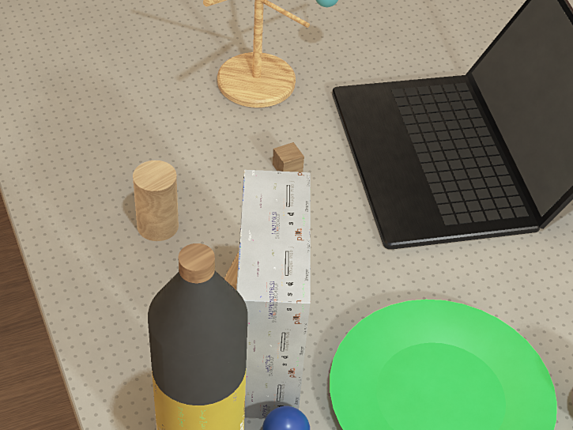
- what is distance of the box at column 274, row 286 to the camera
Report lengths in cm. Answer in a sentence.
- In camera coordinates, the box at column 274, row 286 has a depth of 97 cm.
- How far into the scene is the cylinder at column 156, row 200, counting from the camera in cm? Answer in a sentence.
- The range from the camera to the cylinder at column 156, row 200 is 122 cm.
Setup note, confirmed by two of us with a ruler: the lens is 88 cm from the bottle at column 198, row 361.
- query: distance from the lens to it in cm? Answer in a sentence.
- The bottle at column 198, row 361 is at a depth of 88 cm.
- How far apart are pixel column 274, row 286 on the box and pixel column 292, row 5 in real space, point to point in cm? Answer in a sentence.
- The 3D distance between pixel column 274, row 286 on the box and pixel column 292, row 5 comes to 75 cm.
